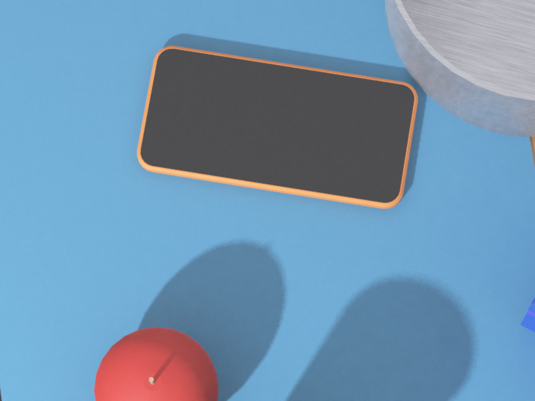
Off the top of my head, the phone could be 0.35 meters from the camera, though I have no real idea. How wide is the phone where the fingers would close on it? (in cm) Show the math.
Depth ~ 134.7 cm
Opposite edges: (267, 190), (287, 63)
Span in the image = sqrt((287 - 267)**2 + (190 - 63)**2) = 129 px
Focal length ~ 2400 px
Actual span = depth * span in the image / focal length = 134.7 * 129 / 2400 = 7.2 cm
